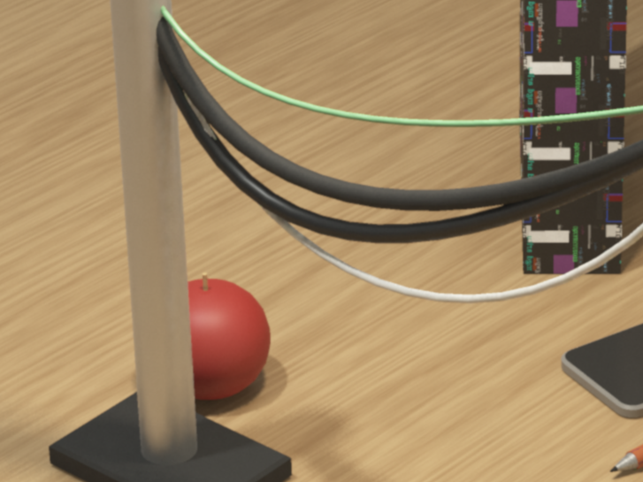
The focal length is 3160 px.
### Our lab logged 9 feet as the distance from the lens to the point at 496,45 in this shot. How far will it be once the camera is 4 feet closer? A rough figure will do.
5 feet

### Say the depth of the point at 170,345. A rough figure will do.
~7 feet

